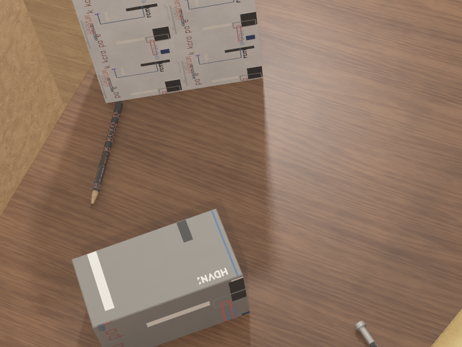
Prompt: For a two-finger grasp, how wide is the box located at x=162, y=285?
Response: 12.8 centimeters

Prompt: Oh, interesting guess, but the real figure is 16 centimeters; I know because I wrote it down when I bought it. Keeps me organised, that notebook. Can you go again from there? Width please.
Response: 16 centimeters

